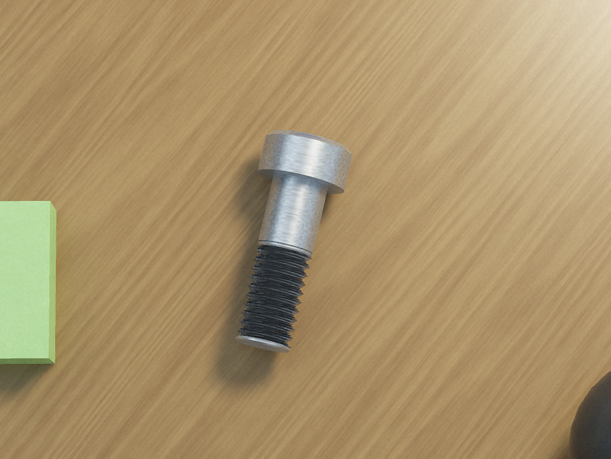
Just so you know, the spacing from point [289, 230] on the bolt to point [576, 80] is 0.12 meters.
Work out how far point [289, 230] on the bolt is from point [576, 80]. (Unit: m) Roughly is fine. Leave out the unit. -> 0.12
